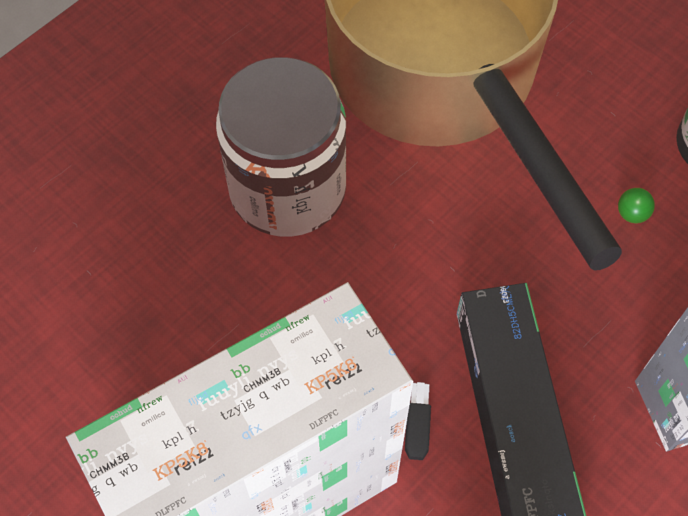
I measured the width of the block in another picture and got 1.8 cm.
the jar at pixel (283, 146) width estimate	8.5 cm
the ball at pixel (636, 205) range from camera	78.8 cm
